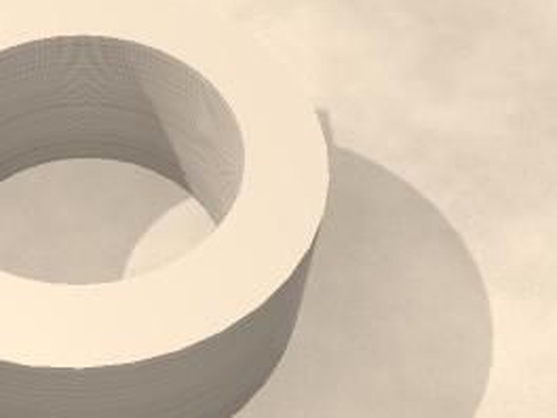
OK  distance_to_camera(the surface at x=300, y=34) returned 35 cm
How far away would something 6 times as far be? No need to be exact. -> 210 cm
